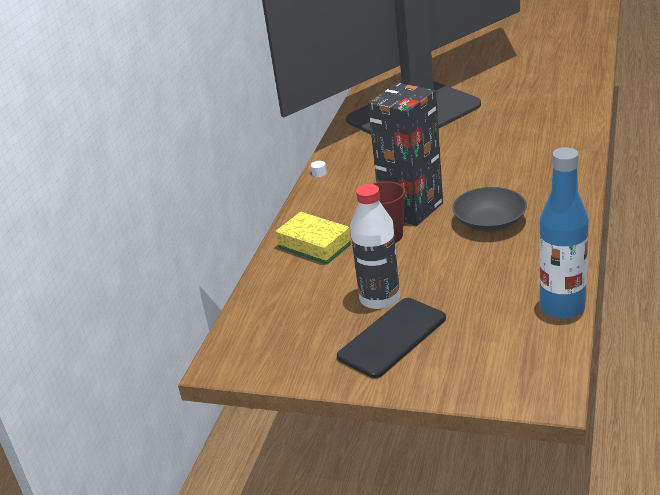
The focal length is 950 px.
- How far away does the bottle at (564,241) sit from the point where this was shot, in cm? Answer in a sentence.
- I'd say 118.5 cm.
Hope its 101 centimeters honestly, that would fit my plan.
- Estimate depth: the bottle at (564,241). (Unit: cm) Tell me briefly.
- Approximately 118.5 cm.
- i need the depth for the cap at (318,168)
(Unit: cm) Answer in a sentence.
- It's roughly 163.7 cm from the lens.
